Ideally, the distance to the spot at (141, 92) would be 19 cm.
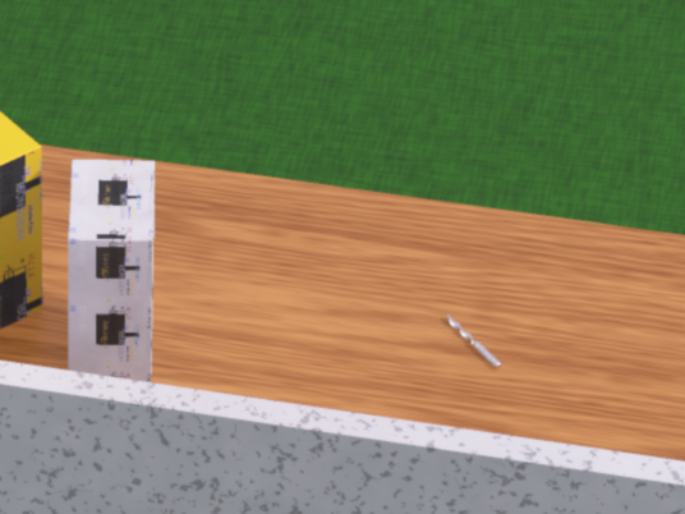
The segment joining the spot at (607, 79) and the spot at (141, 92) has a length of 52 cm.
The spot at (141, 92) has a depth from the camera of 537 cm.
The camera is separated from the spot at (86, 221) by 351 cm.
